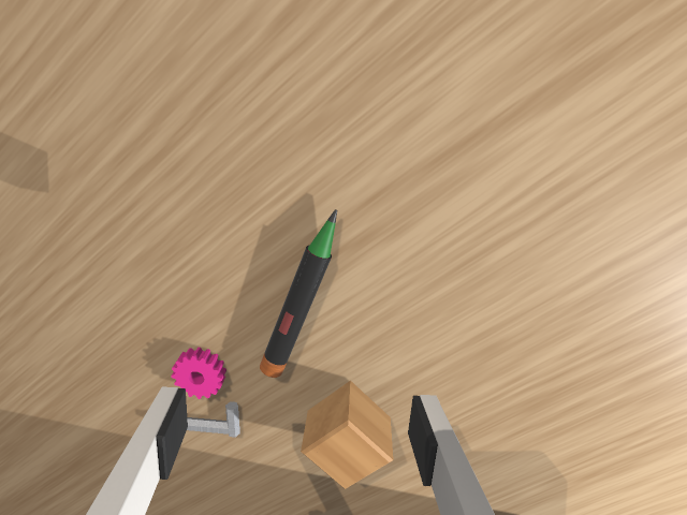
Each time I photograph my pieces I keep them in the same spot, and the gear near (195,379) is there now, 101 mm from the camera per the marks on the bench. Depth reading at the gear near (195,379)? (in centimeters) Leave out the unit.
10.1

